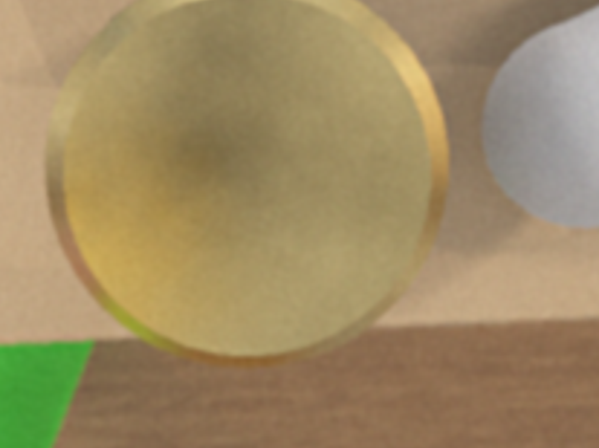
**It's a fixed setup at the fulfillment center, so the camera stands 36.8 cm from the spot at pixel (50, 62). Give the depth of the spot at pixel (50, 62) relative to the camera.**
36.8 cm.

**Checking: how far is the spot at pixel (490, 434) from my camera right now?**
Approx. 140.1 cm.

